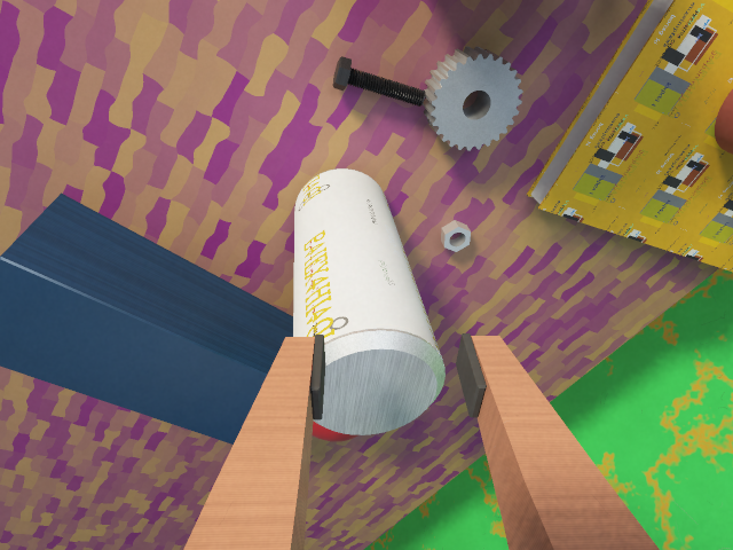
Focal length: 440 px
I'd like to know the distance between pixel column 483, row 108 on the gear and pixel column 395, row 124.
My estimate is 0.045 m.
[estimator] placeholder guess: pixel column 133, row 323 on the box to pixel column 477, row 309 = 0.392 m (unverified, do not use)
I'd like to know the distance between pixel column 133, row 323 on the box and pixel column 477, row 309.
That's roughly 0.22 m.
